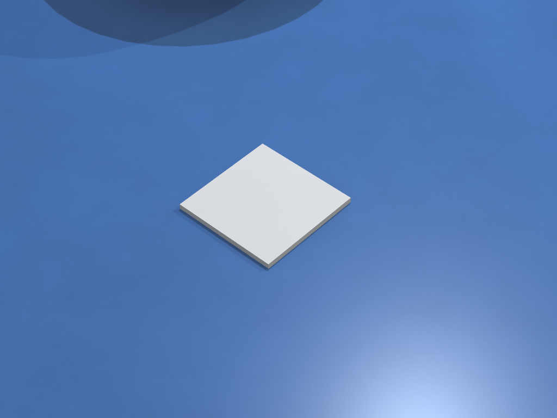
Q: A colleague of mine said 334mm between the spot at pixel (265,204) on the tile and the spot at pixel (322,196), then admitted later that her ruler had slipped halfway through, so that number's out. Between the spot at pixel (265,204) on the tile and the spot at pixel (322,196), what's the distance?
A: 29mm
